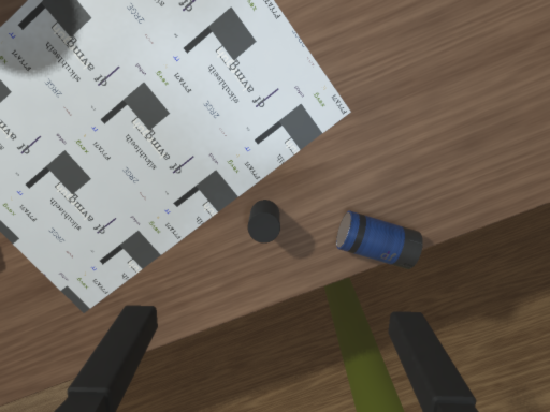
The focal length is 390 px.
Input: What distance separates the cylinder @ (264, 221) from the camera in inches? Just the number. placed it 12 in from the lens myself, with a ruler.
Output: 12
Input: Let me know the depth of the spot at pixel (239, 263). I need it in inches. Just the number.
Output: 14
